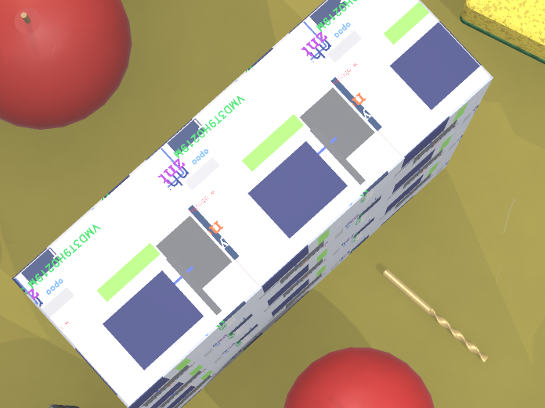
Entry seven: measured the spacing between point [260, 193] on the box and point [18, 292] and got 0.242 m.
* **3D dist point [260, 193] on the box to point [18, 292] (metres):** 0.242
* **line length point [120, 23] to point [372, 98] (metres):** 0.201
